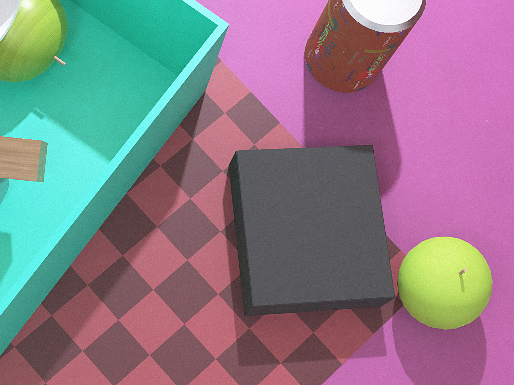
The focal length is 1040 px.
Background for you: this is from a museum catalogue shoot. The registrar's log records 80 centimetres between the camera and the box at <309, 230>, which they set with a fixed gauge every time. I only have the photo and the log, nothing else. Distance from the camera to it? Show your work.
Depth ≈ 80.0 cm (from the question)
No estimate is needed, so the answer is 80.0 cm.
